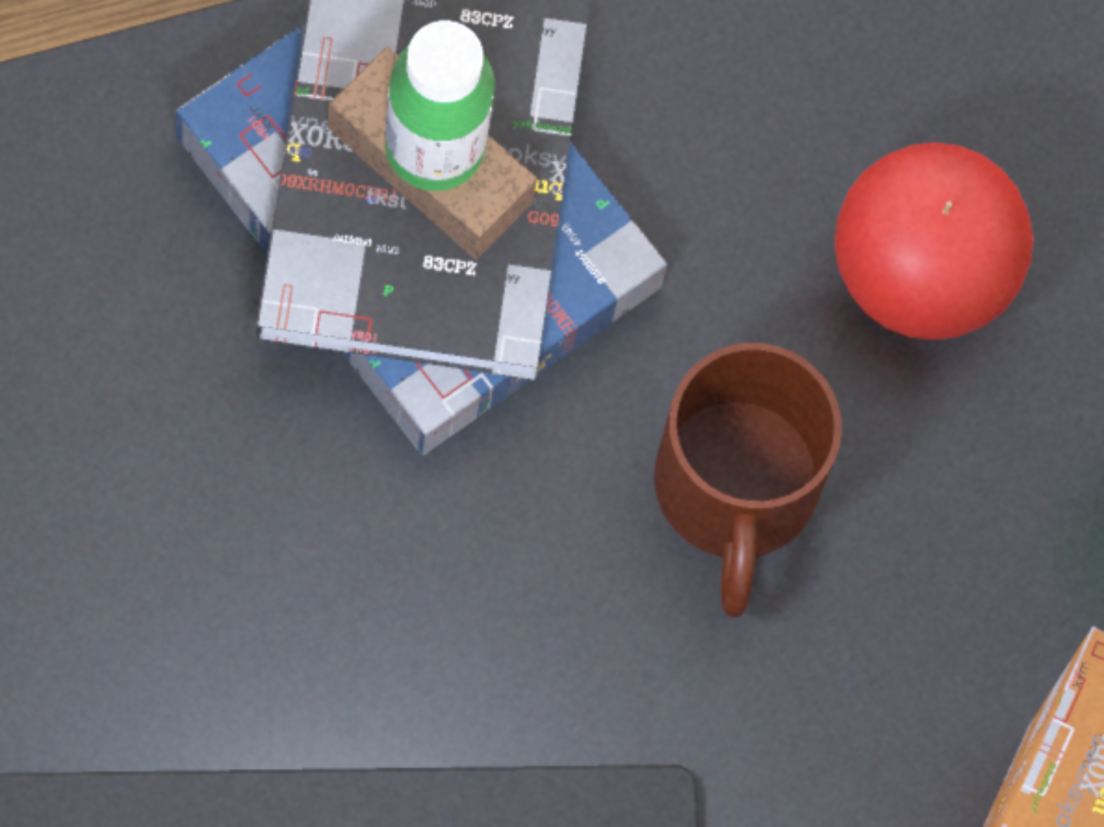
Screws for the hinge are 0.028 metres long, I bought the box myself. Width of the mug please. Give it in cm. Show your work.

Distance: about 218.9 cm
Opposite edges: (661, 443), (815, 506)
Apparent size = sqrt((815 - 661)^2 + (506 - 443)^2) = 166 px
Focal length: about 5250 px
True size = distance * apparent size / focal length = 218.9 * 166 / 5250 = 6.9 cm
